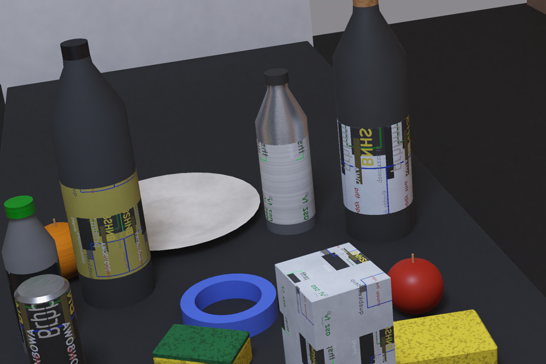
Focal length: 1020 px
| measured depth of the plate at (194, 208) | 56 inches. |
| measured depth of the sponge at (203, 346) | 41 inches. |
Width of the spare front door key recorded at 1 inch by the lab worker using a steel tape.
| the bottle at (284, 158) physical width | 2.5 inches. |
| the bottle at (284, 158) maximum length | 8.6 inches. |
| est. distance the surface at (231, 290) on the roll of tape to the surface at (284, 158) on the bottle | 7.6 inches. |
